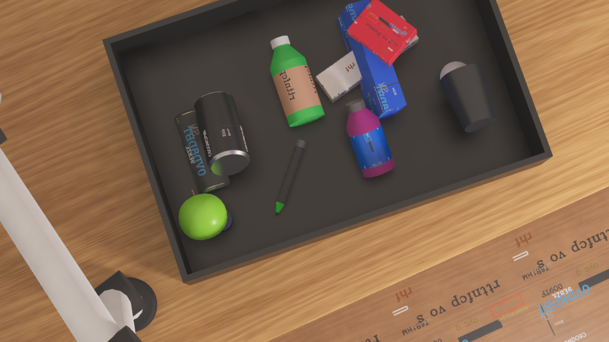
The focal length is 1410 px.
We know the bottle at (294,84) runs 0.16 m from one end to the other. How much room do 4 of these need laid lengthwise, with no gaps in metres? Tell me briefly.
It works out to 0.64 m.
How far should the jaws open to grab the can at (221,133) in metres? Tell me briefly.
0.07 m wide.
